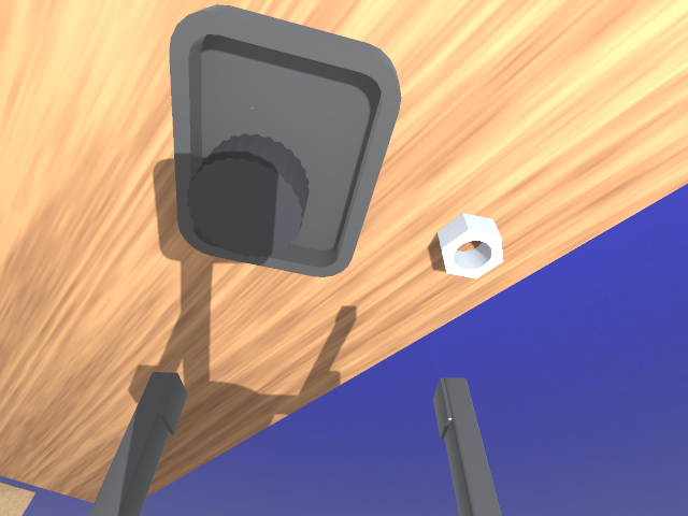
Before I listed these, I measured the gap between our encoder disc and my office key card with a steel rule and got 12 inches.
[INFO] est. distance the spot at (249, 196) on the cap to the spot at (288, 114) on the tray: 1.7 inches
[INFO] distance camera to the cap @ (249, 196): 7.2 inches
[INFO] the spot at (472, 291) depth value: 10.2 inches
